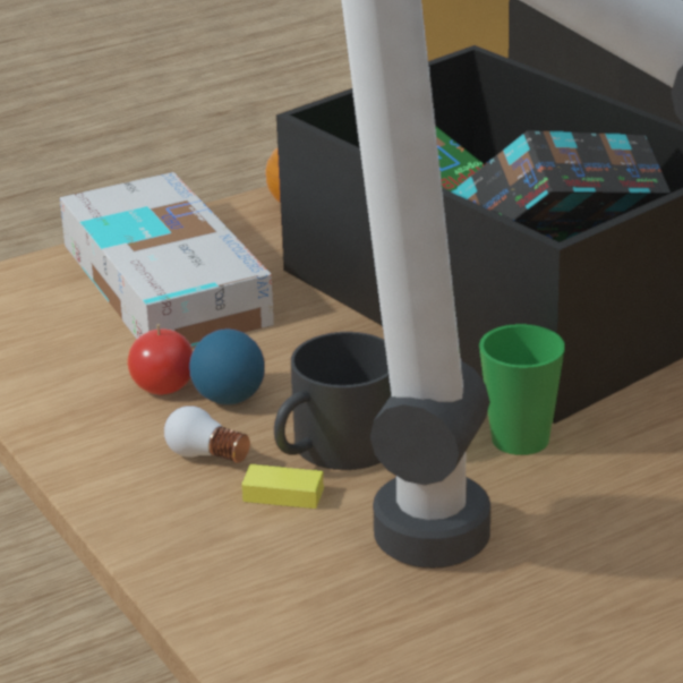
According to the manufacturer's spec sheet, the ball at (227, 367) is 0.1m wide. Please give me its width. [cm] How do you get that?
Actual size = 10.0 cm (from the question)
There's nothing to calculate: the width is 10.0 cm.
